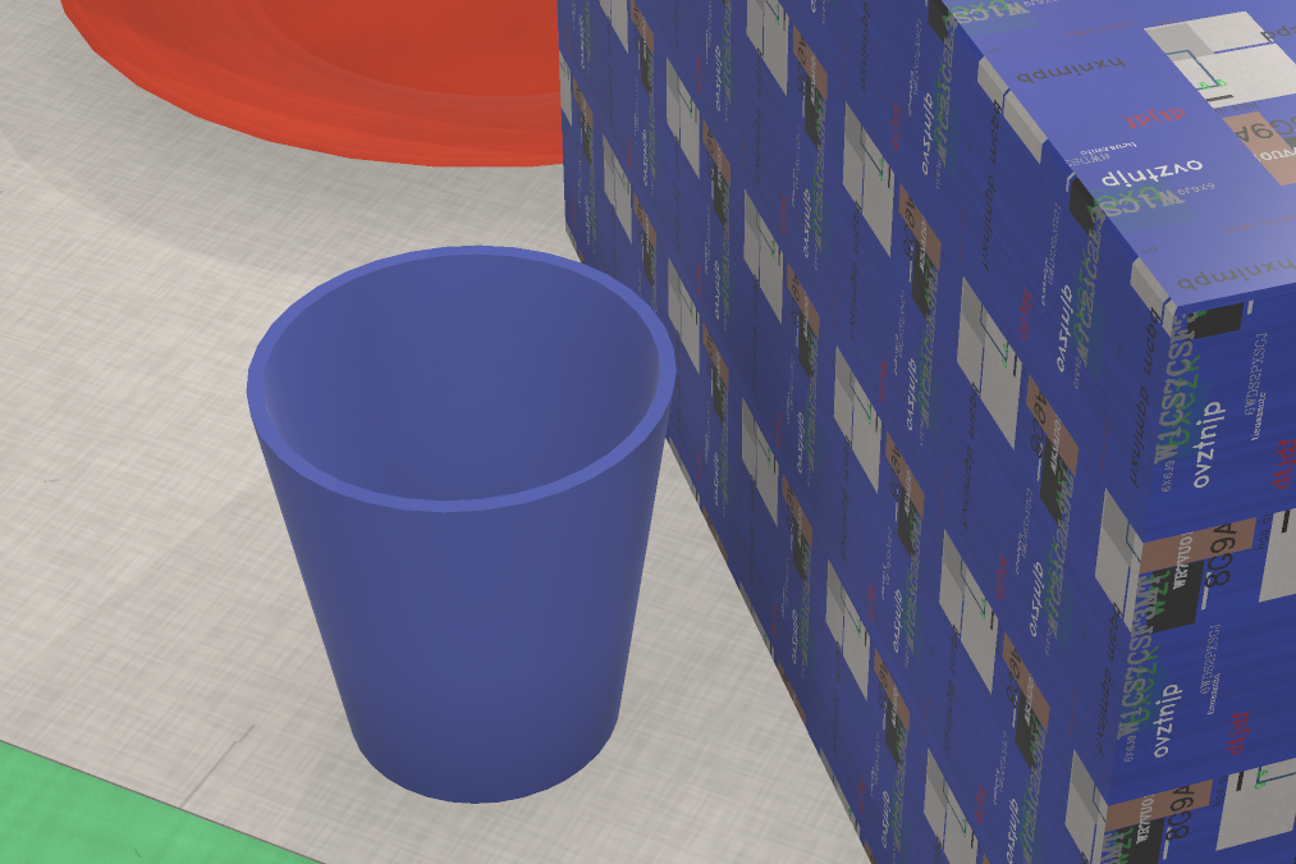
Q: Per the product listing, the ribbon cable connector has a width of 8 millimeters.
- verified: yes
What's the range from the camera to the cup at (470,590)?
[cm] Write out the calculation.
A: Real size ~ 7.0 cm
Endpoints: (302, 576), (660, 461)
Size in pixels = sqrt((660 - 302)**2 + (576 - 461)**2) = 376 px
Focal length ~ 2640 px
Depth = focal length * real size / size in pixels = 2640 * 7.0 / 376 = 49.1 cm
